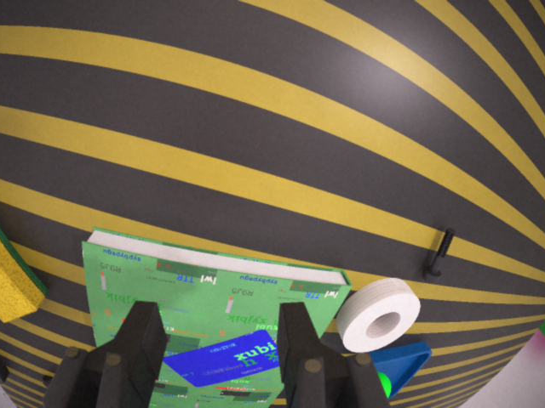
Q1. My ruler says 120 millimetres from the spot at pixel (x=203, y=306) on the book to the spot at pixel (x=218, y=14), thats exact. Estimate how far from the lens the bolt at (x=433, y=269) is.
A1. 144 millimetres from the camera.

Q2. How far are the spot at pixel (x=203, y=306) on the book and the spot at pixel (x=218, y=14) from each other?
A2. Straight line: 120 millimetres.

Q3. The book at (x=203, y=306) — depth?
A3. It's 117 millimetres away.

